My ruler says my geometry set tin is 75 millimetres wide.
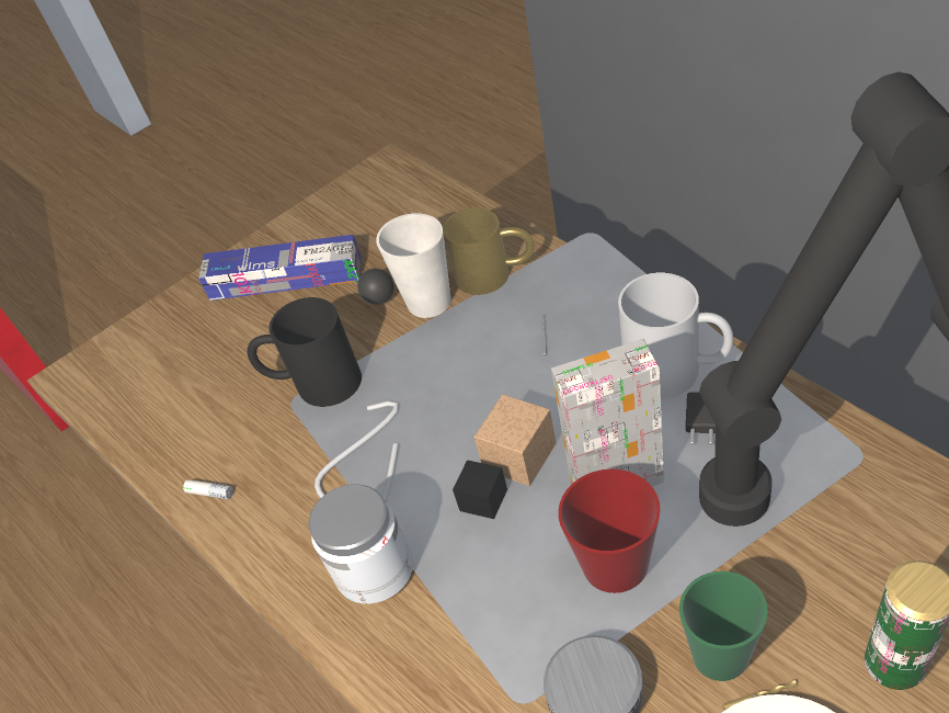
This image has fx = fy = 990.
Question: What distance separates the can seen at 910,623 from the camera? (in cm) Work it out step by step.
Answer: True span: about 5.0 cm
Opposite edges: (877, 614), (941, 636)
Span in pixels = sqrt((941 - 877)^2 + (636 - 614)^2) = 68 px
Distance = focal length * true span / span in pixels = 990 * 5.0 / 68 = 72.8 cm
